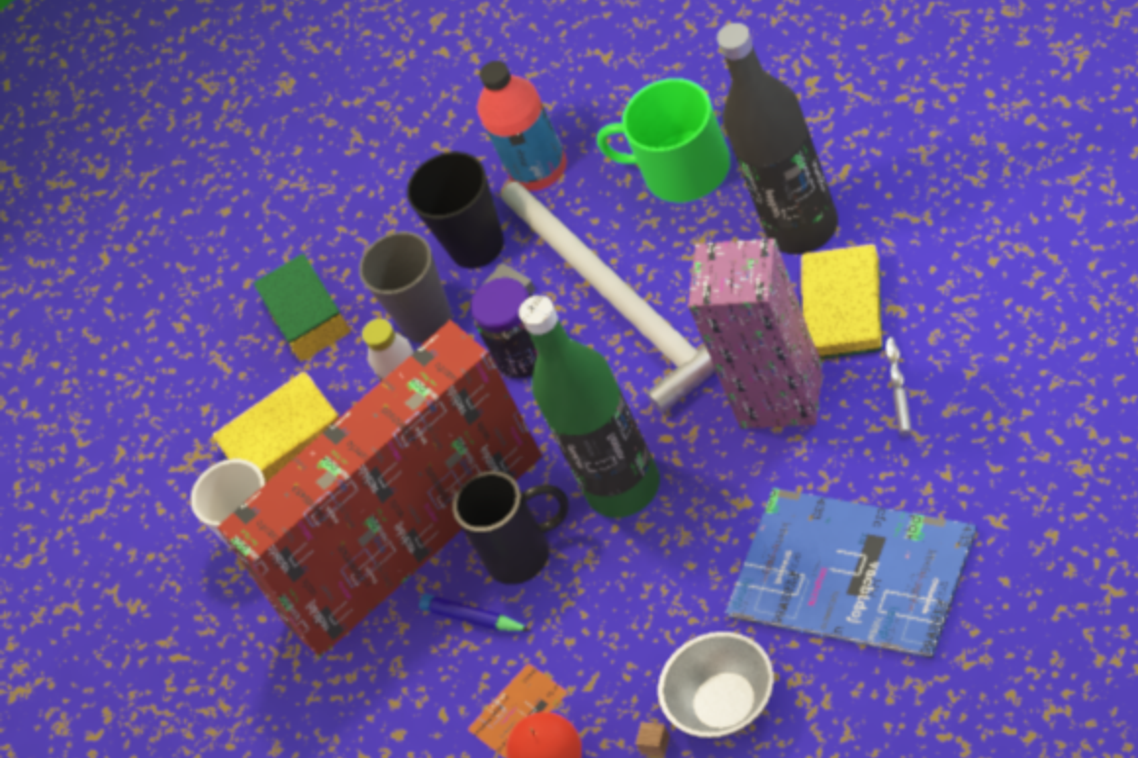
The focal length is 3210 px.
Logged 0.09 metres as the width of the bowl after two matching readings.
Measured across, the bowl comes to 0.09 metres.
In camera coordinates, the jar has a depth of 2.8 metres.
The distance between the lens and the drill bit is 2.75 metres.
